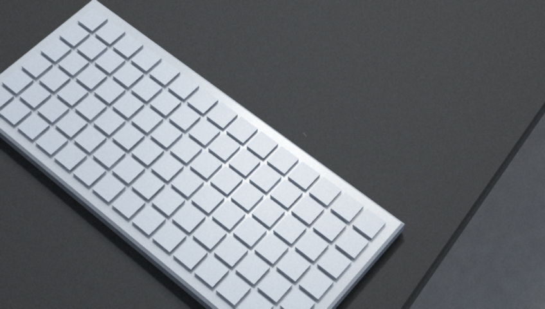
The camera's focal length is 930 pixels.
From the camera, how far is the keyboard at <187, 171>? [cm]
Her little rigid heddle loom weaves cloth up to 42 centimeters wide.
~64.7 centimeters
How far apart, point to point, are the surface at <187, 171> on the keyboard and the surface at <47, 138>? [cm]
~10.3 centimeters
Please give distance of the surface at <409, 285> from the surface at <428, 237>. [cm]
~3.9 centimeters
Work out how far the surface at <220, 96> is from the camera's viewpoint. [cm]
~68.3 centimeters
